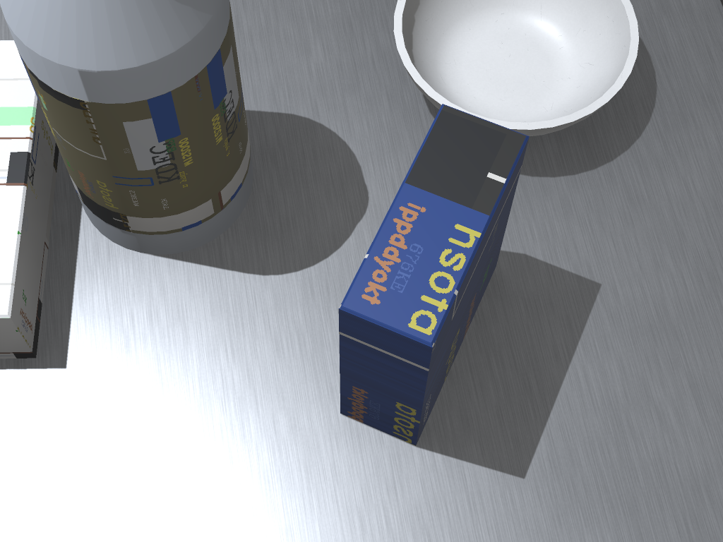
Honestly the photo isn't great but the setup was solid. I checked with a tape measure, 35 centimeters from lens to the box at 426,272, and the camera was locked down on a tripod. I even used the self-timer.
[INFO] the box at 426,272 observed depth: 35 centimeters
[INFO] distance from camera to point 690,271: 45.8 centimeters
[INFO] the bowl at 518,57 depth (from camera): 49.8 centimeters
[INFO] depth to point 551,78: 49.3 centimeters
